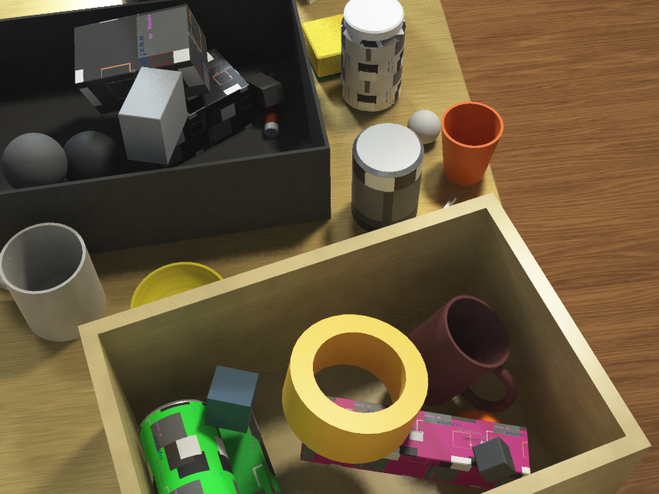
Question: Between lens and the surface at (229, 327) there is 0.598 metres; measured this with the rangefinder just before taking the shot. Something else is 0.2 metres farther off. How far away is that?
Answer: 0.798 metres

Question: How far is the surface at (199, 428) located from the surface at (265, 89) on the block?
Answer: 0.338 metres

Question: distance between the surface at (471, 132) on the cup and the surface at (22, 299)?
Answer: 0.388 metres

